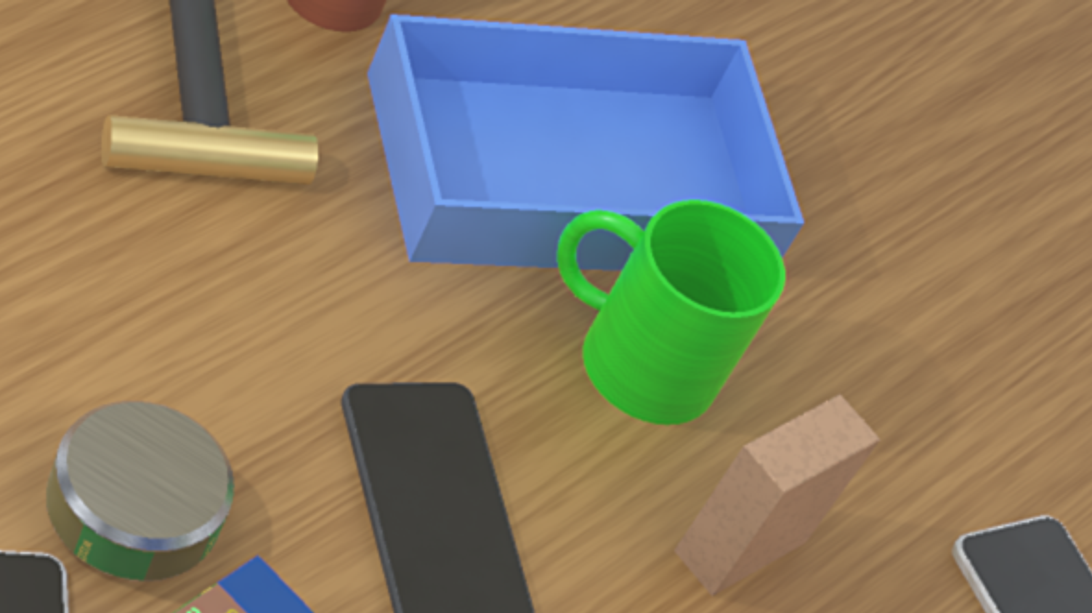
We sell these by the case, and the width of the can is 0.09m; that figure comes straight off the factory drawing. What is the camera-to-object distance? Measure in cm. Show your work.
Actual size = 9.0 cm (as stated)
Edges: (53, 462), (223, 519)
Apparent size = sqrt((223 - 53)^2 + (519 - 462)^2) = 179 px
Focal length ≈ 2810 px
Depth = focal length * actual size / apparent size = 2810 * 9.0 / 179 = 141.3 cm
